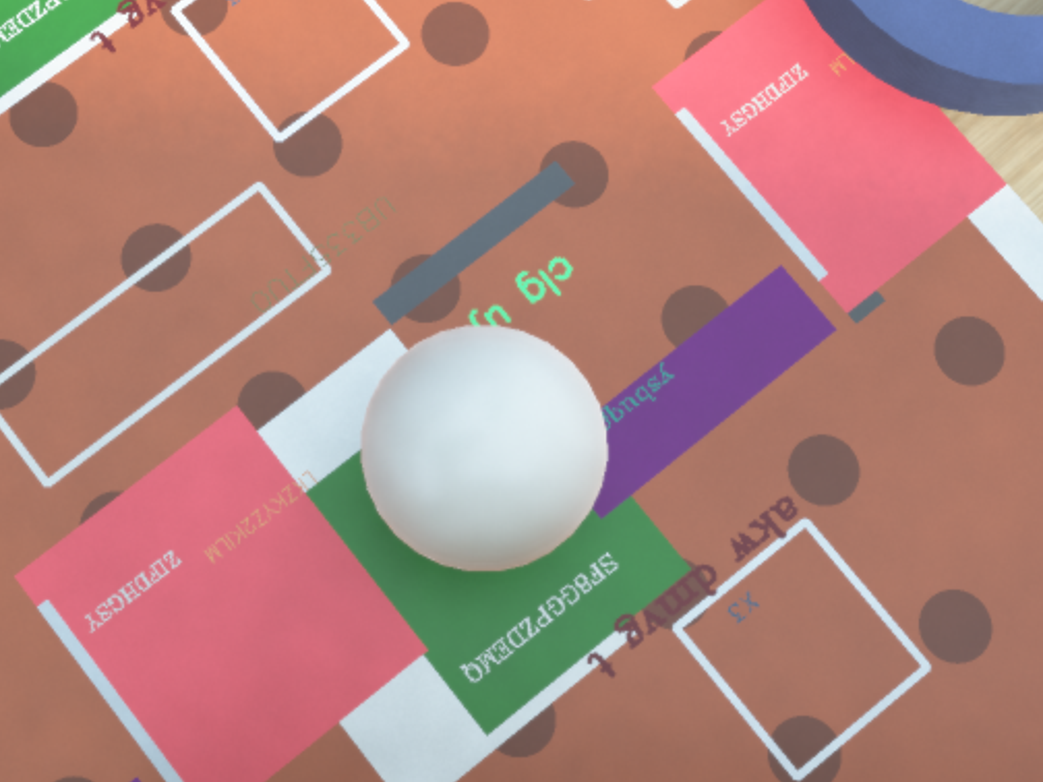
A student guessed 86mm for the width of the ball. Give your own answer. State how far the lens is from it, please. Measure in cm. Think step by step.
Actual size ≈ 5.4 cm
Endpoints: (363, 447), (605, 447)
Size in pixels = 605 − 363 = 242 px
Focal length ≈ 1820 px
Depth = focal length × actual size / size in pixels = 1820 × 5.4 / 242 = 40.6 cm
